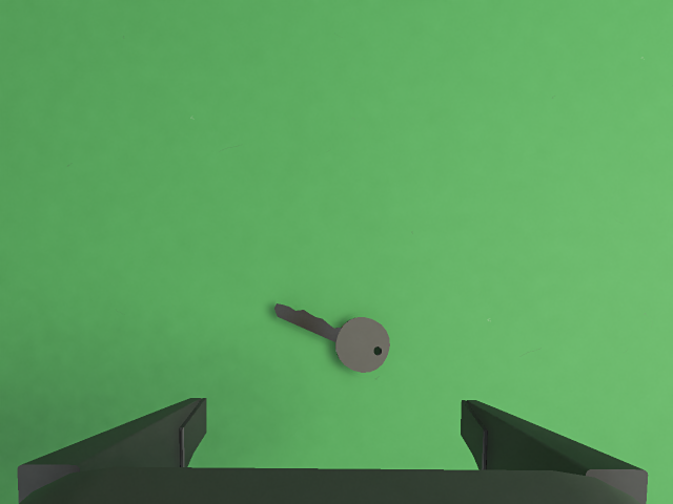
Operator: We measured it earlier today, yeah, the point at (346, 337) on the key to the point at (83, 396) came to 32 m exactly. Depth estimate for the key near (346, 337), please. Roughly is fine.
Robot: 0.19 m
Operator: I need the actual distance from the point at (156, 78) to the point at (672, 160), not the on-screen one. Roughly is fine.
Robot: 0.28 m
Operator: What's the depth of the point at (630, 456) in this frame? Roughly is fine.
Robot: 0.2 m
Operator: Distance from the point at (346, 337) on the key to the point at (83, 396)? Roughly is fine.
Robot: I think there's been a mix-up: it looks like 0.12 m, not 32 m.
